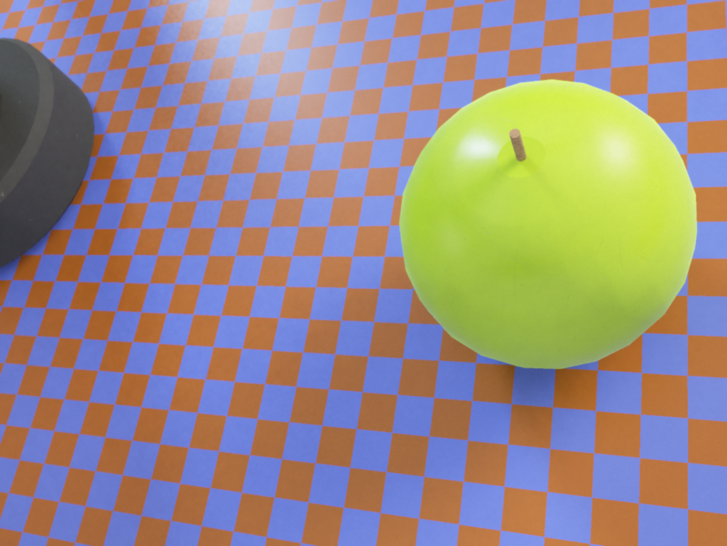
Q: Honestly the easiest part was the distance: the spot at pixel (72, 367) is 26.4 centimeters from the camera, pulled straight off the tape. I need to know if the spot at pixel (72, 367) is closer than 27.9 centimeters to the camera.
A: yes
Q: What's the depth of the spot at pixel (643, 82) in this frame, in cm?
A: 23
